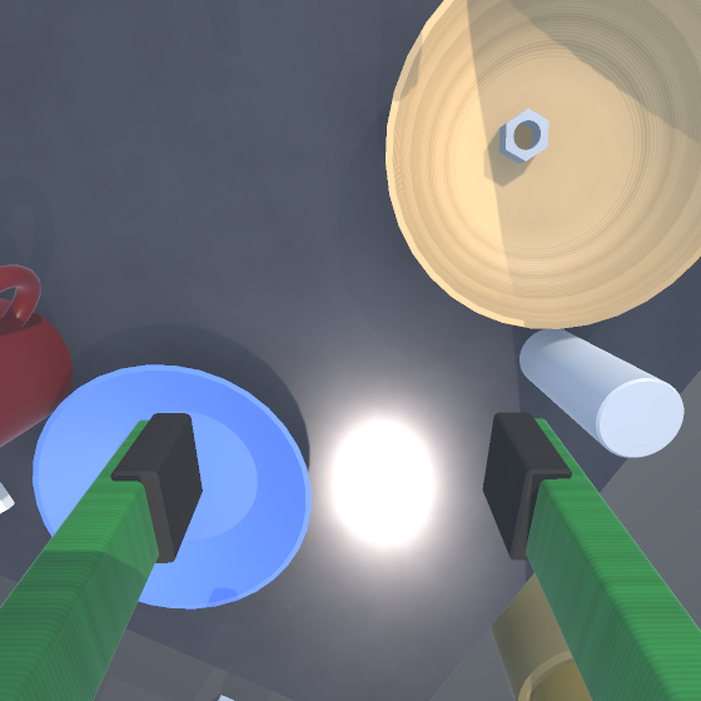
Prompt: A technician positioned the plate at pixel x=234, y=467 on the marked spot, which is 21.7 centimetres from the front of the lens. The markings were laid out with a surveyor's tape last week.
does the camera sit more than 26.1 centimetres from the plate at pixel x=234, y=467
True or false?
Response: False.

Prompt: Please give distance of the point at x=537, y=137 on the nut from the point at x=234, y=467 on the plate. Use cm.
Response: Approximately 19 centimetres.

